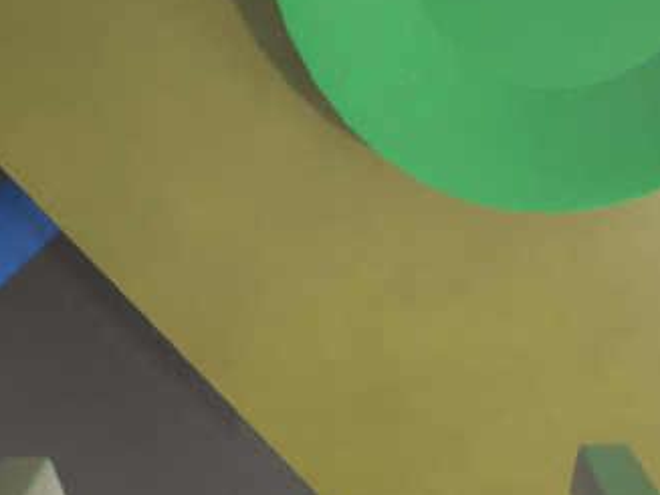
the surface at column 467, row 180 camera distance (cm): 27
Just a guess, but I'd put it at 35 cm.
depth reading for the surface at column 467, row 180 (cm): 27
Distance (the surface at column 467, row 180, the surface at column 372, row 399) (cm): 15
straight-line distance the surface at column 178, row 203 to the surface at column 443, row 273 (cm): 14
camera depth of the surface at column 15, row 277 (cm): 59
